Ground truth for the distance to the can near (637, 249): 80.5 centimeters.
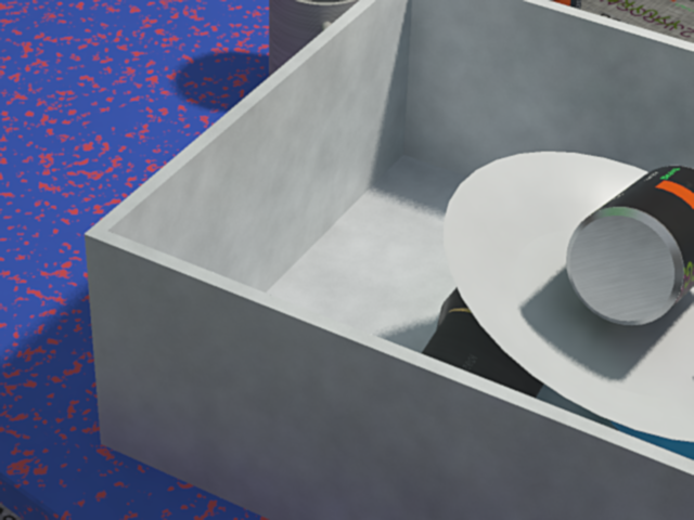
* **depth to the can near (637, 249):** 80.5 centimeters
